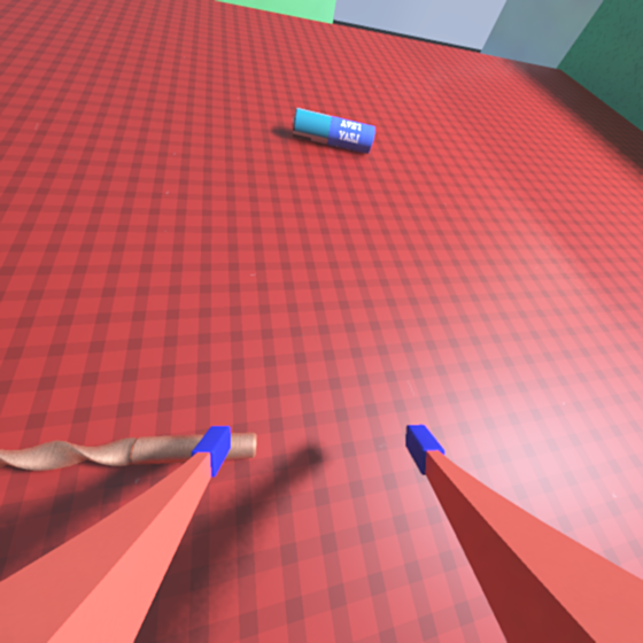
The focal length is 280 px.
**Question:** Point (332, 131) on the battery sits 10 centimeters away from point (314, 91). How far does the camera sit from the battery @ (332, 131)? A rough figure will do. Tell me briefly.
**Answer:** The distance from the camera to the battery @ (332, 131) is 22 centimeters.

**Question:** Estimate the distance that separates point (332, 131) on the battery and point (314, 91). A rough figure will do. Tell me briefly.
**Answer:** Taking depth into account, point (332, 131) on the battery and point (314, 91) are 10 centimeters apart.

